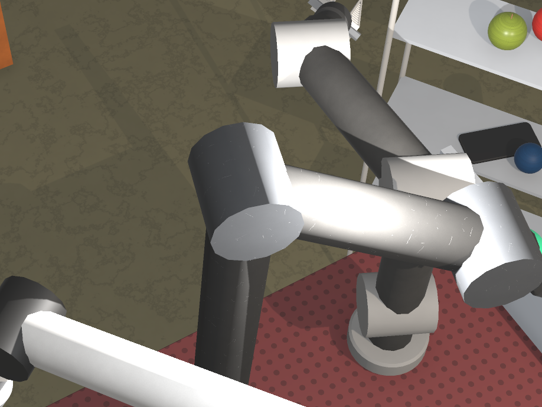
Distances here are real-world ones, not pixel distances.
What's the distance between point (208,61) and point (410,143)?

1.889 m

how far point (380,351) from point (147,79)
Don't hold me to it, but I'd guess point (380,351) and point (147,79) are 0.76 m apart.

1.7 m

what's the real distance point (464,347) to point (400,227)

0.651 m

